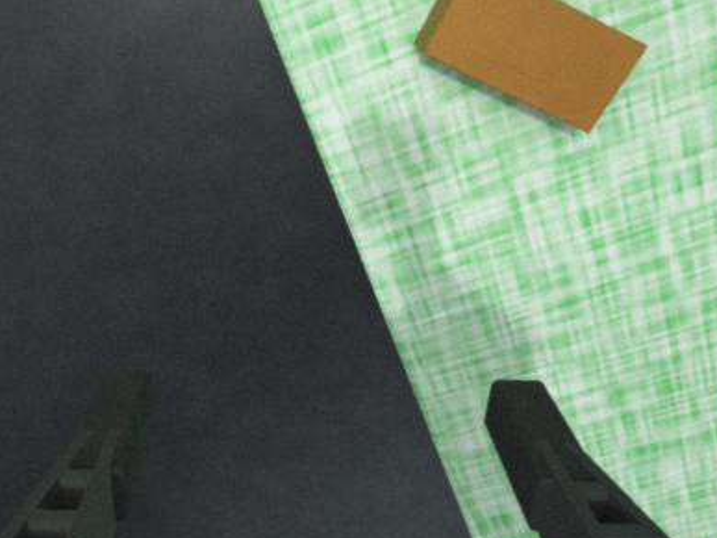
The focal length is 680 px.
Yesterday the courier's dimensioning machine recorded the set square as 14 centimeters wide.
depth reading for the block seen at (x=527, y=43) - 25 centimeters
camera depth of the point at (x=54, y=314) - 117 centimeters
